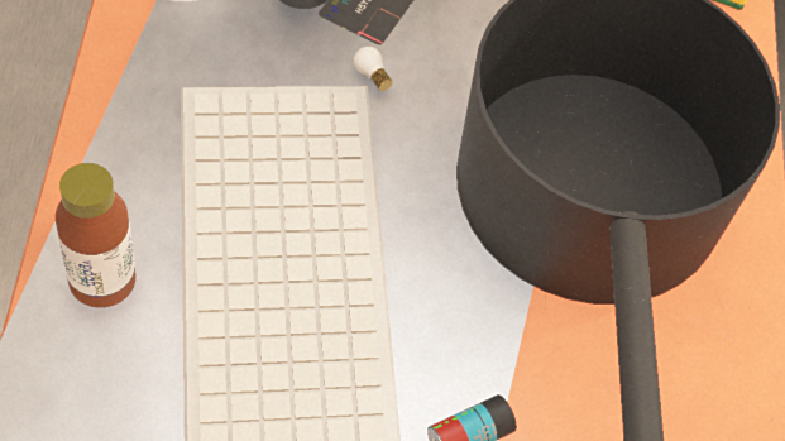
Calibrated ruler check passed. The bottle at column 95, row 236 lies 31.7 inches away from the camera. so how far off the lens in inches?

31.7 inches

